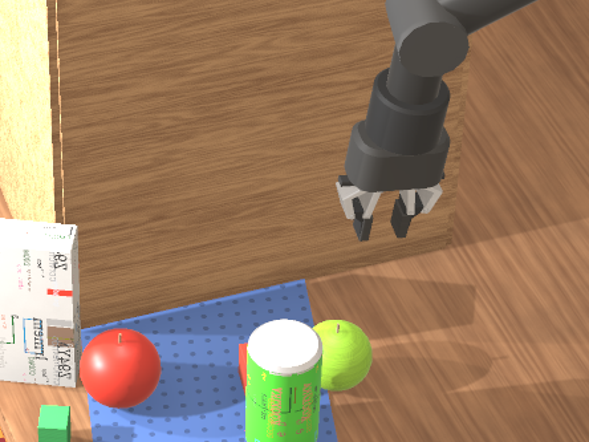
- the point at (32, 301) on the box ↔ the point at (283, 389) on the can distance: 0.24 m
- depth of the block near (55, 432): 2.36 m
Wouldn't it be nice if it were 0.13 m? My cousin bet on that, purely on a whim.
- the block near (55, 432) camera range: 2.36 m
